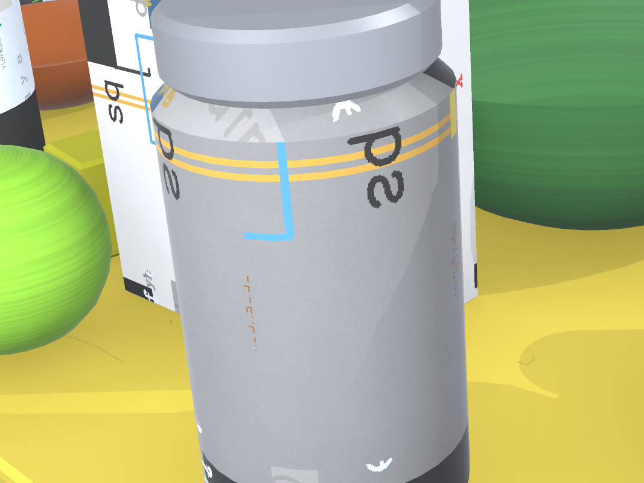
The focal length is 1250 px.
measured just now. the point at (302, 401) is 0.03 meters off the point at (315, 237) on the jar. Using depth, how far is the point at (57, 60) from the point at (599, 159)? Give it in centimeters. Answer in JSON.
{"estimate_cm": 28.9}
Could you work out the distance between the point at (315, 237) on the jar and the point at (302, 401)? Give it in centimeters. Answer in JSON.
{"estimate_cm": 3}
